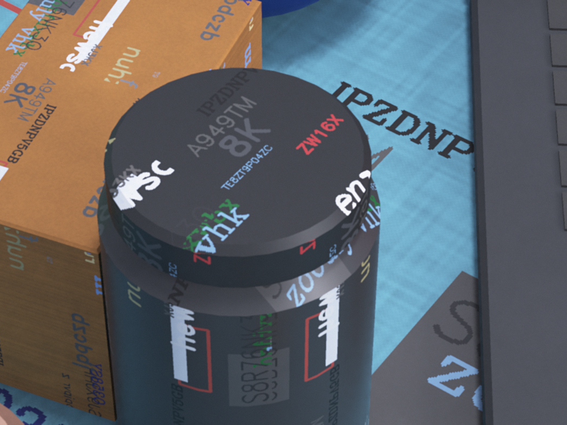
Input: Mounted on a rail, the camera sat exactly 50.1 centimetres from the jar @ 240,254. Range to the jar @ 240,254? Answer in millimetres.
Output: 501 mm.
